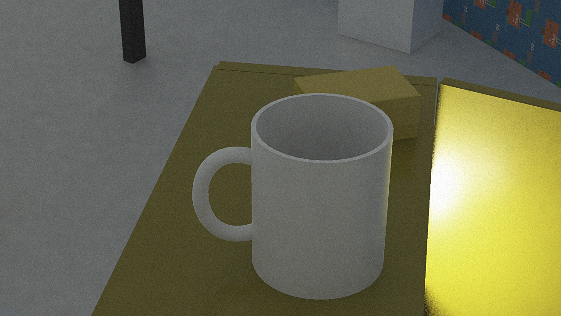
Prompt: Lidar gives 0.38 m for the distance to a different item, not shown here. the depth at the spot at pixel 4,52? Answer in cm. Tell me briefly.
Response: 396.7 centimetres, roughly.

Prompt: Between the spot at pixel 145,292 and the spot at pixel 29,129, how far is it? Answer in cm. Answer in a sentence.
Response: I get 293.1 centimetres.

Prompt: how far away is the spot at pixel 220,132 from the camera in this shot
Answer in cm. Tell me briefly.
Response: Somewhere near 79.1 centimetres.

